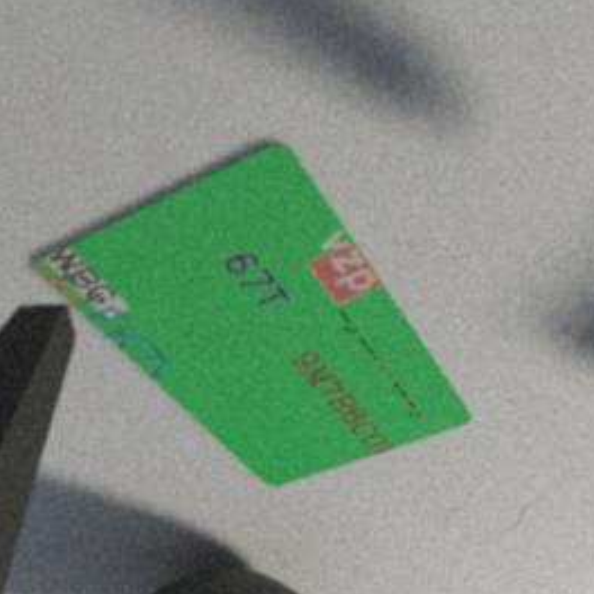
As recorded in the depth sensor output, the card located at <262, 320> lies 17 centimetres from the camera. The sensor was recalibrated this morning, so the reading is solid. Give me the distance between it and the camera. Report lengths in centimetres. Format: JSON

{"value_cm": 17}

